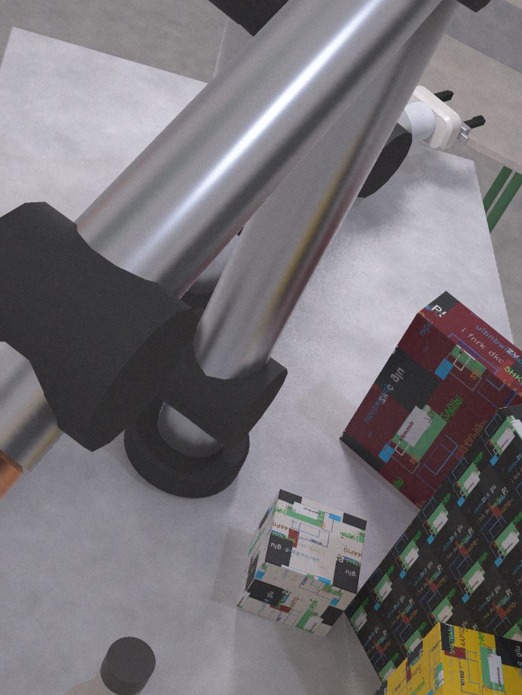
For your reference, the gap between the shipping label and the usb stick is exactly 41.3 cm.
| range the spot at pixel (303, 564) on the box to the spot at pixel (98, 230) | 46.3 cm |
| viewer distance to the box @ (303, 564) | 93.6 cm |
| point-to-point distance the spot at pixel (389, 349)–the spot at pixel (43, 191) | 43.9 cm |
